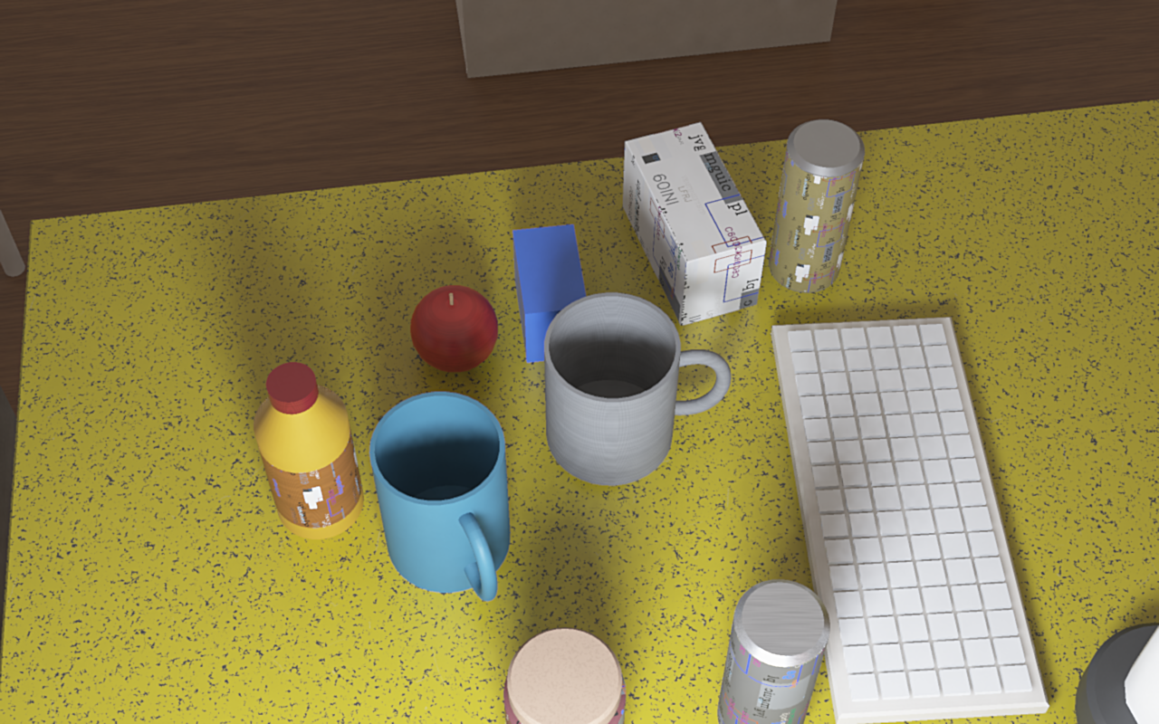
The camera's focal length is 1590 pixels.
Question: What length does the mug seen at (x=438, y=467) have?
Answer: 133 mm or so.

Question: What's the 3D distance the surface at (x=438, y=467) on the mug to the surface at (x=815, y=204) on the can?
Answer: About 314 mm apart.

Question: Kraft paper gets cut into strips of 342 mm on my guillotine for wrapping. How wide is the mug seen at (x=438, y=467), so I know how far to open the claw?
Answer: Close to 79 mm.

